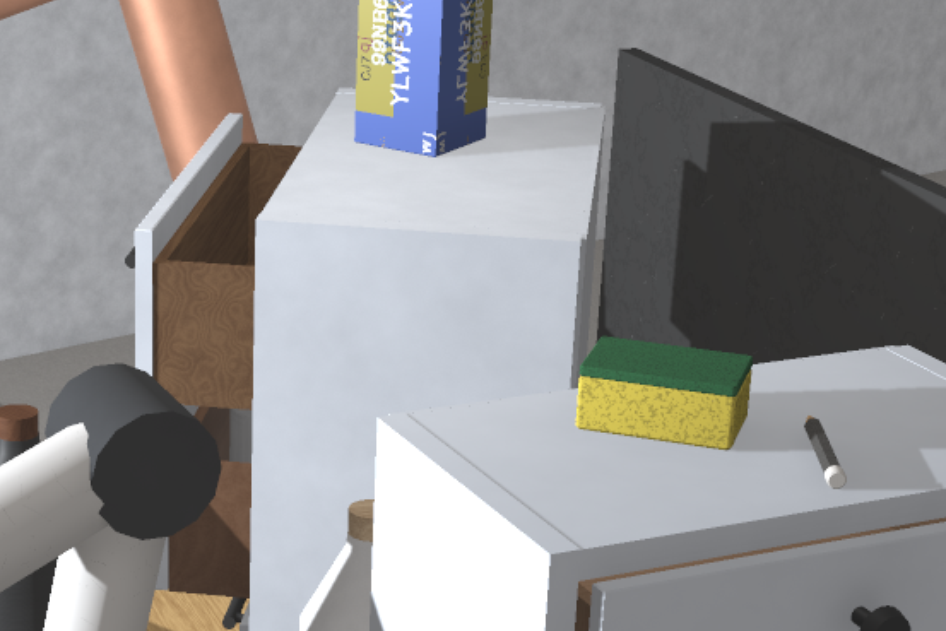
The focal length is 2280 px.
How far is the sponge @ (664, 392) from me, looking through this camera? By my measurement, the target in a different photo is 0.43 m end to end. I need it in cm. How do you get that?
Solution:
Actual size ≈ 9.2 cm
Edges: (578, 381), (746, 404)
Size in pixels = sqrt((746 - 578)^2 + (404 - 381)^2) = 170 px
Depth = focal length * actual size / size in pixels = 2280 * 9.2 / 170 = 123.4 cm
